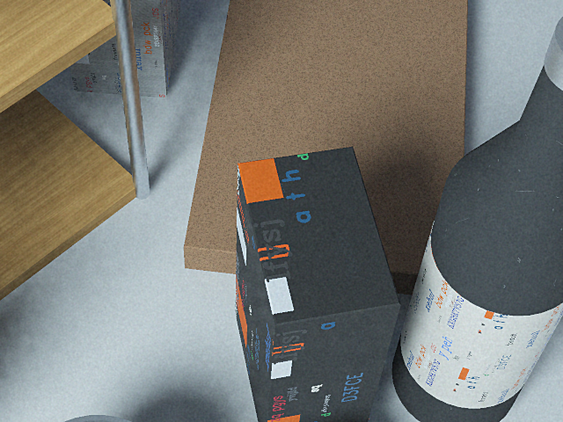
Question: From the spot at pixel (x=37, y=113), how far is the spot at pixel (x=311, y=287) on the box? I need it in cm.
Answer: 31.4

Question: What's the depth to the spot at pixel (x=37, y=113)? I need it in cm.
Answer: 74.4

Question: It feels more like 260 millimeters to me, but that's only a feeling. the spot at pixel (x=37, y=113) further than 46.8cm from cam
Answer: yes

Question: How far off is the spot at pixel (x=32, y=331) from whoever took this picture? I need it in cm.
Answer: 66.7

